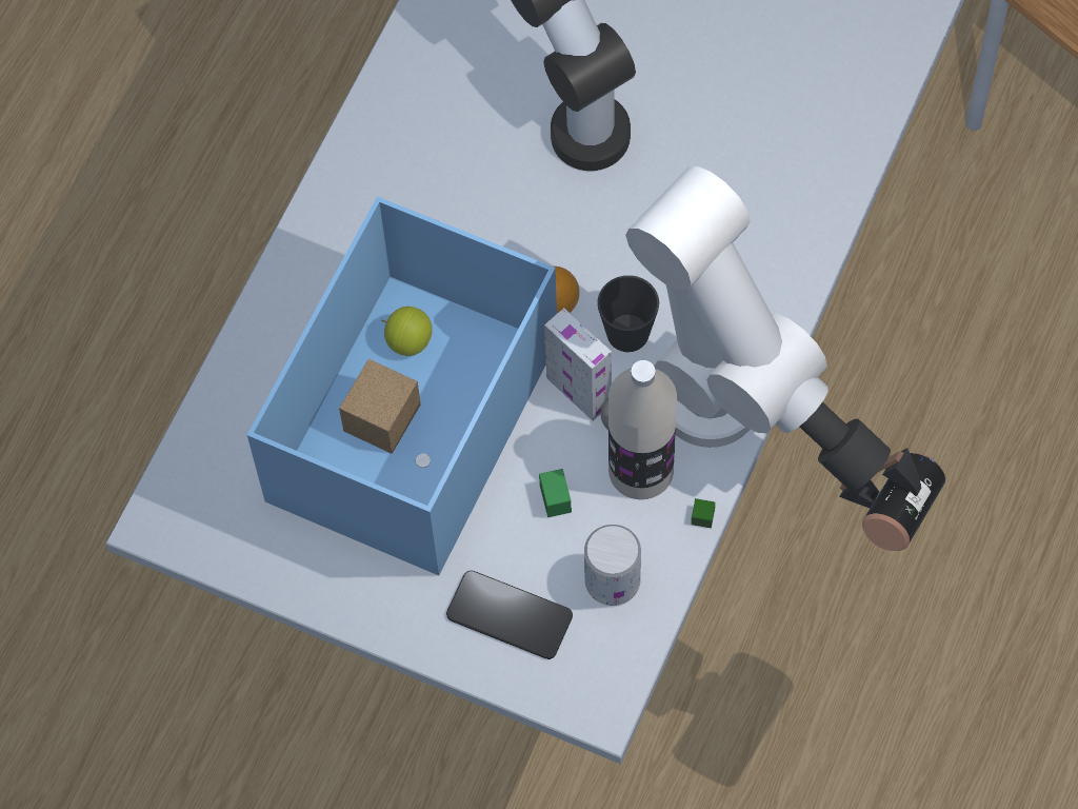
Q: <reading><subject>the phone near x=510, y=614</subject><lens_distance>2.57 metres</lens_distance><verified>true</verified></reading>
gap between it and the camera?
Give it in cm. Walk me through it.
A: Depth = 257.0 cm (as stated)
There's nothing to calculate: the depth is 257.0 cm.
